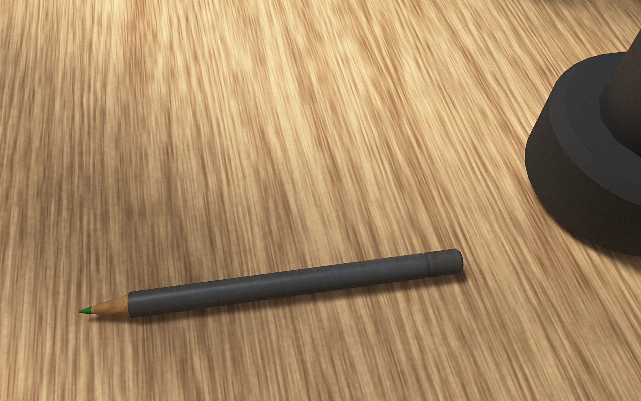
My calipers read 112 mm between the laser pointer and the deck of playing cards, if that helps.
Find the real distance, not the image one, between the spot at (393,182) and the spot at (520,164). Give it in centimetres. 5.2 centimetres
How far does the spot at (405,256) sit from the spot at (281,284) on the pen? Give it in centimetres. 4.3 centimetres
